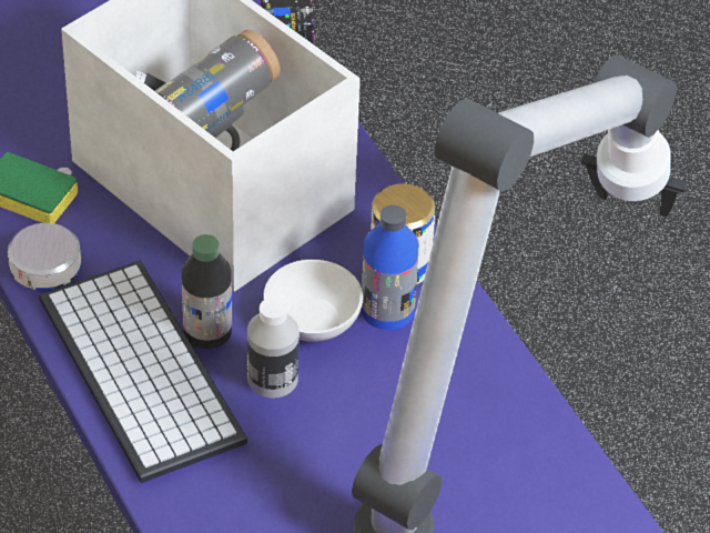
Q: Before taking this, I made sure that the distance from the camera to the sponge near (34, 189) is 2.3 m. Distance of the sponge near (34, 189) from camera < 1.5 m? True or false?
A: false
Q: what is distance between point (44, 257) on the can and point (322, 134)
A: 0.3 m
